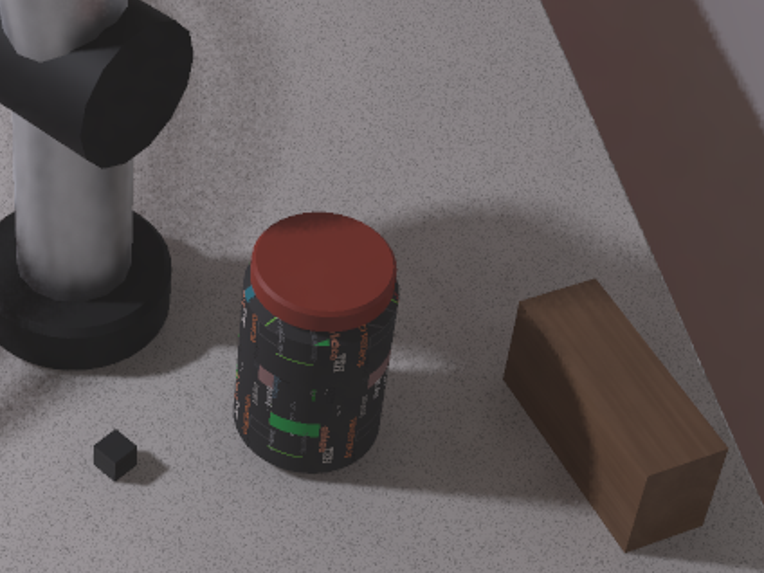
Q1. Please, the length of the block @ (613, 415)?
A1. Approx. 14.4 cm

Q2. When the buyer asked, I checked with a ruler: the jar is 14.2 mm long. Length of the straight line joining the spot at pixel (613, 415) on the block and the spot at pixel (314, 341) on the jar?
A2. Approx. 16.3 cm

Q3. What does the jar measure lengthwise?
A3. I think there's been a mix-up: it looks like 14.2 cm, not 14.2 mm.

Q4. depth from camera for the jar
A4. Approx. 101 cm

